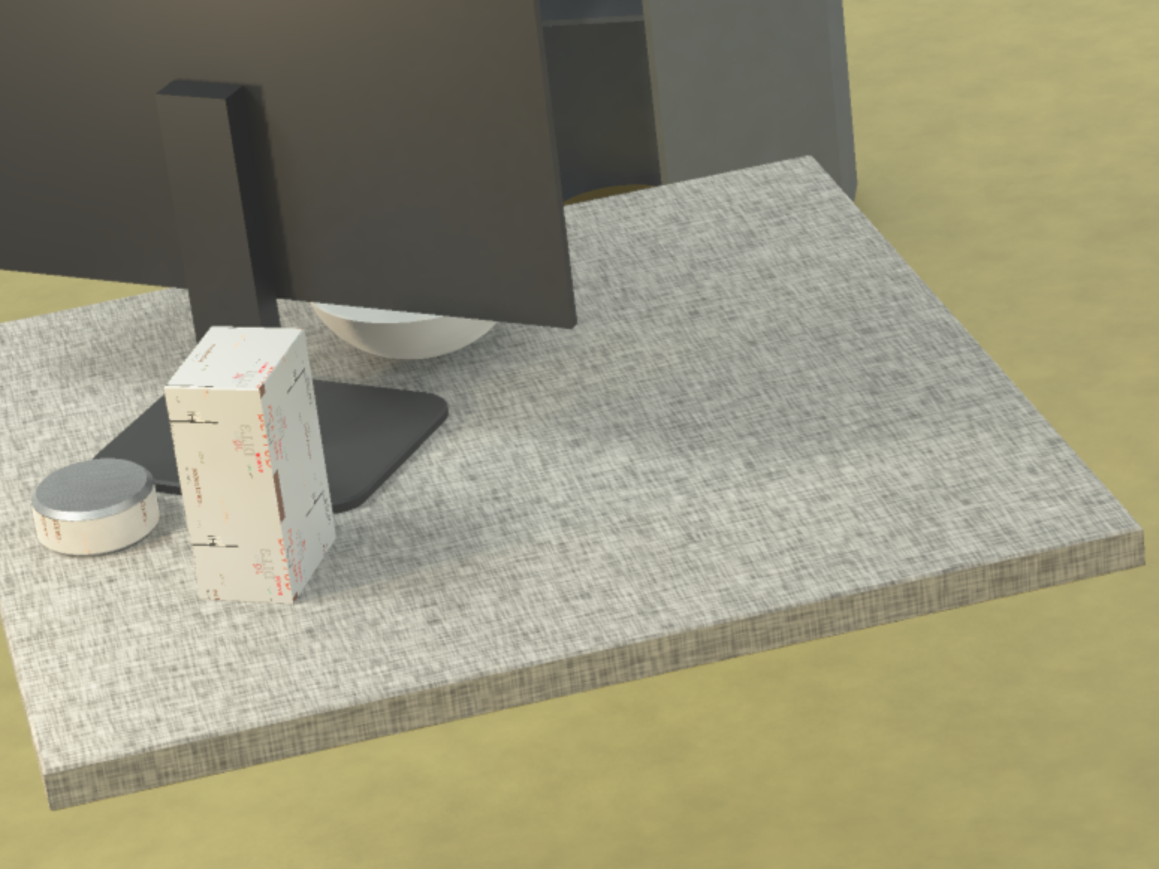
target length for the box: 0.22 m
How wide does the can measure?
0.08 m

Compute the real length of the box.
0.18 m

